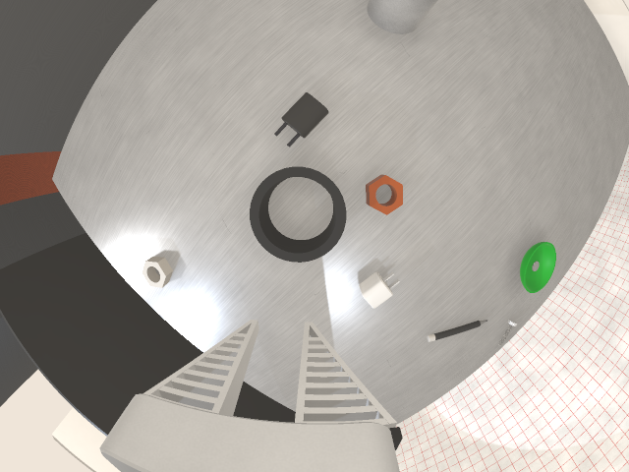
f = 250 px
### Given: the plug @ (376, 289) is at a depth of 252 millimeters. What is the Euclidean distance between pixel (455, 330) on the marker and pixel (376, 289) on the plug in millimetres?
approximately 159 millimeters

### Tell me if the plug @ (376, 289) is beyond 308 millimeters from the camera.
no

